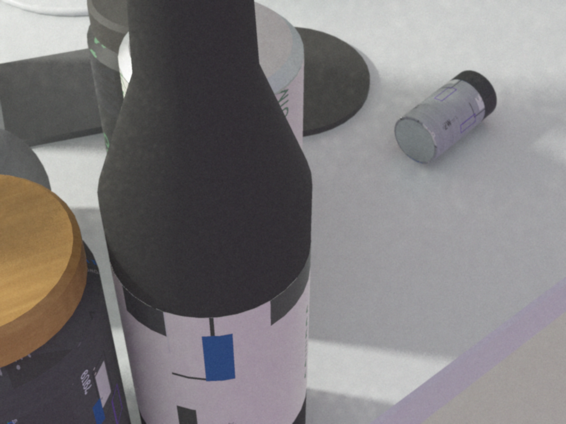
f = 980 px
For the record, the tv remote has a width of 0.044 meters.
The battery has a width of 0.025 meters.
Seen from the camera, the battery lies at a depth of 0.468 meters.
